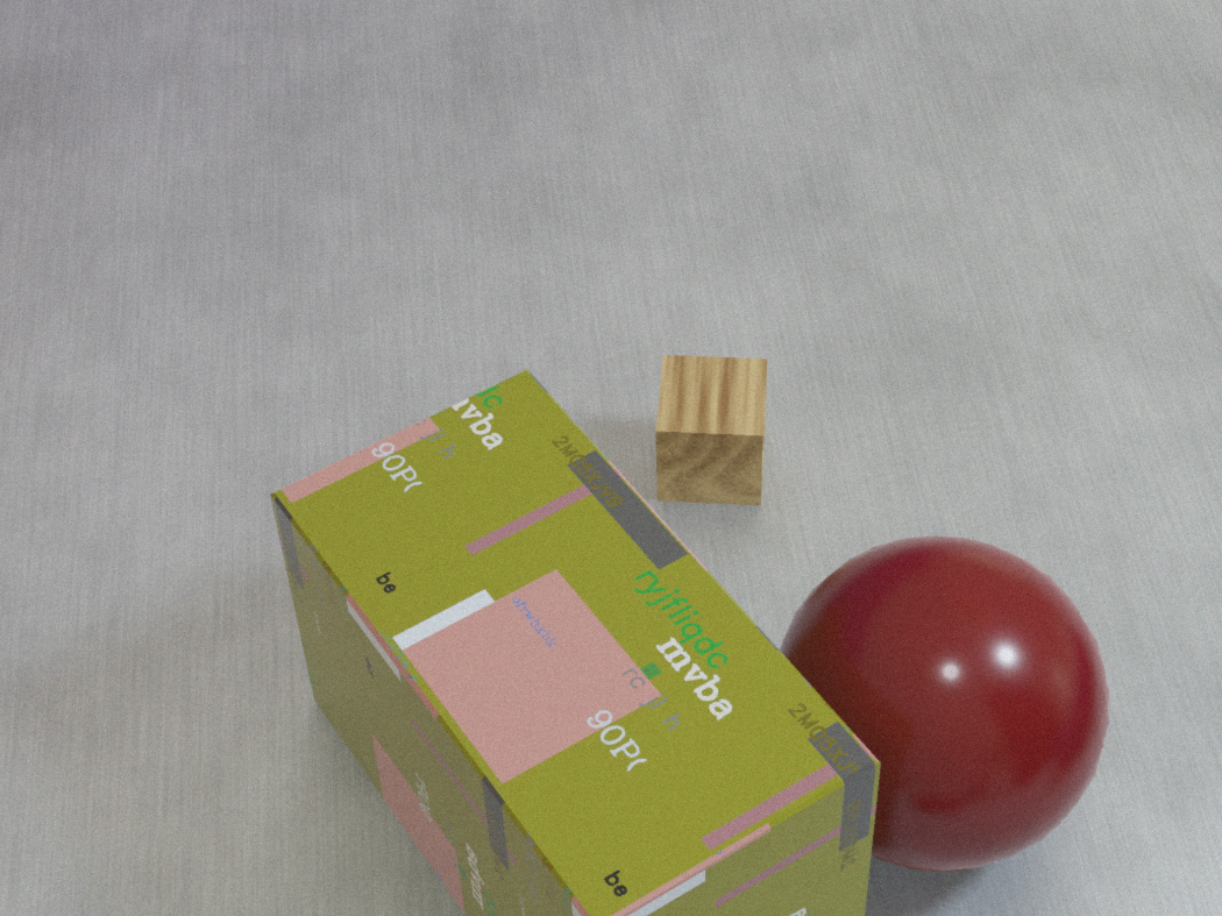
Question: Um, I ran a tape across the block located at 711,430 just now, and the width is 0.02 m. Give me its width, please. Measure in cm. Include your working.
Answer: Actual span: about 2.0 cm (your figure)
Answer: 2.0 cm
